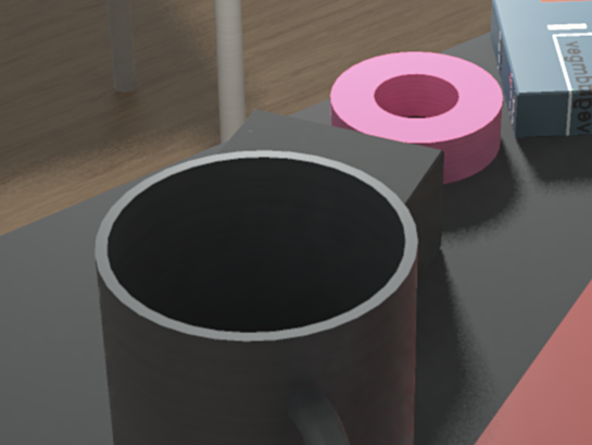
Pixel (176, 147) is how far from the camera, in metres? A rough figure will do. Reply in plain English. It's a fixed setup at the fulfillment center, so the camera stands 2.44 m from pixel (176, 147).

It's 2.44 m away.

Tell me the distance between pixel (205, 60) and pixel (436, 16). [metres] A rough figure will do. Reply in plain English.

It comes to 0.33 m.

